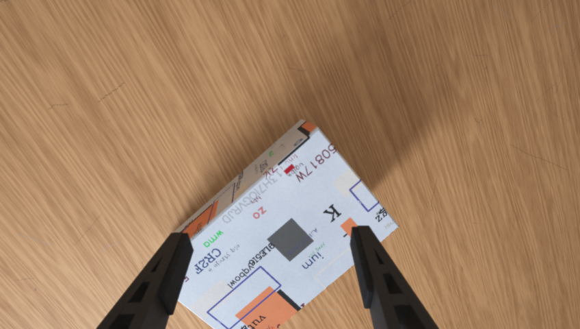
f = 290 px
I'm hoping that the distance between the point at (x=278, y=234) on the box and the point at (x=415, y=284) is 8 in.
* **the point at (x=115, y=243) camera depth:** 7 in
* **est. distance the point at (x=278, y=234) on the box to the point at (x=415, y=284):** 5 in
